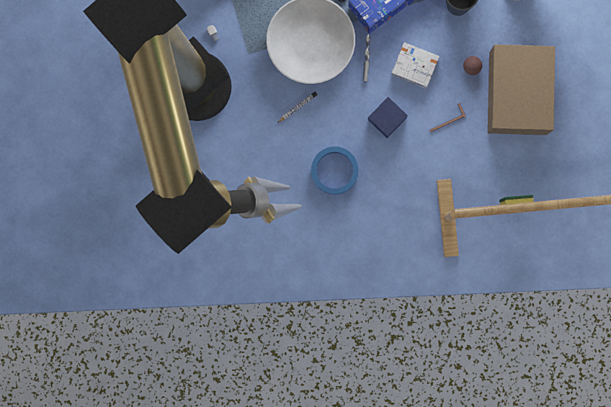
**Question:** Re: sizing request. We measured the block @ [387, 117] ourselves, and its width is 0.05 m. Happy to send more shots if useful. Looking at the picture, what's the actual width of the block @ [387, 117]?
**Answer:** From what you told me, 0.05 m.

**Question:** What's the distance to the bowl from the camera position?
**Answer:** The camera is 1.89 m from the bowl.

